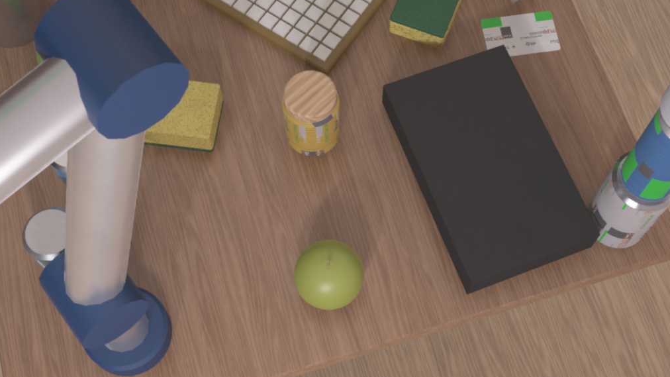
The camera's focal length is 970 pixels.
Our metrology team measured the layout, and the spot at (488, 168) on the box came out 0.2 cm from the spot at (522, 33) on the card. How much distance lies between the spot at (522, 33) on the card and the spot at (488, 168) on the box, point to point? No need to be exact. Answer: I think there's been a mix-up: it looks like 0.2 m, not 0.2 cm.
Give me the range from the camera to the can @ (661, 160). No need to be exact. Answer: Roughly 0.85 m
